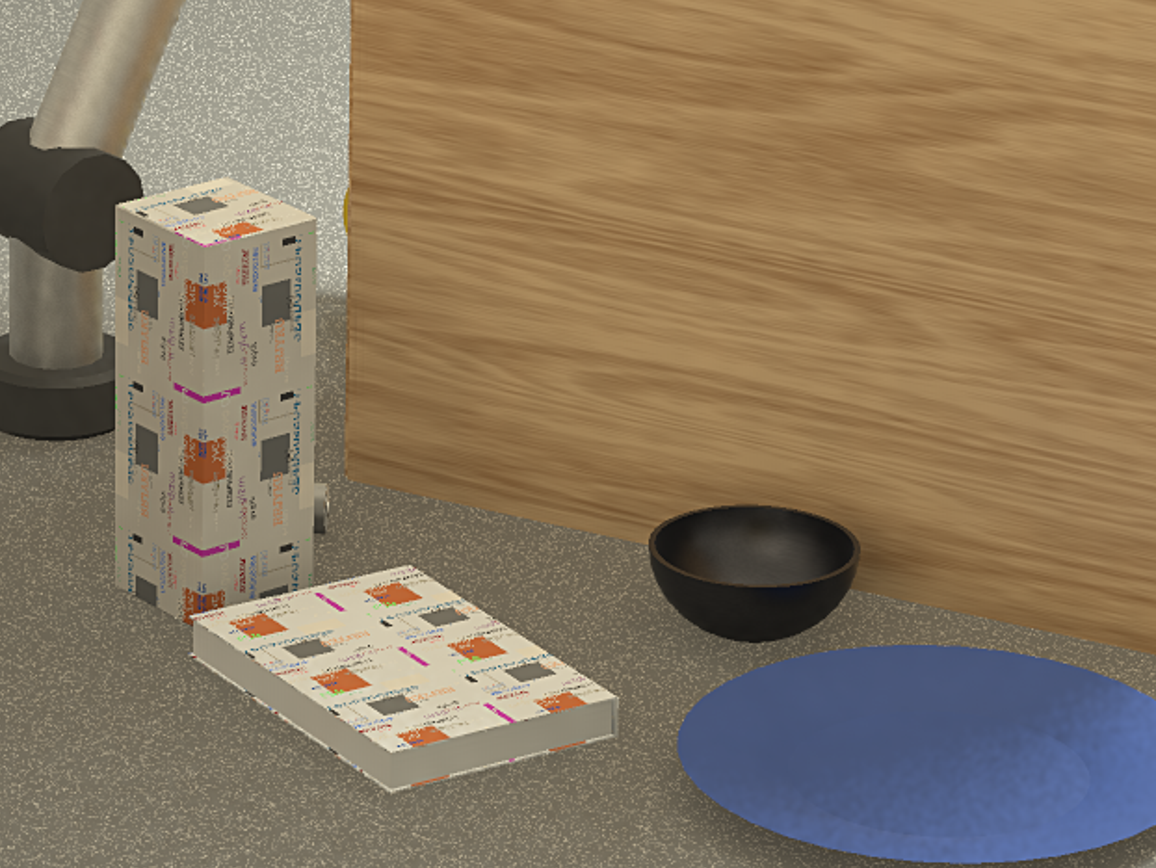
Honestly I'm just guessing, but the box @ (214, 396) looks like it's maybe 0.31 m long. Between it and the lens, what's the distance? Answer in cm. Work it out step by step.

Actual size ≈ 21.0 cm
Opposite edges: (216, 181), (216, 608)
Size in the image = 608 − 181 = 427 px
Focal length ≈ 7170 px
Depth = focal length × actual size ÷ size in the image = 7170 × 21.0 ÷ 427 = 352.6 cm
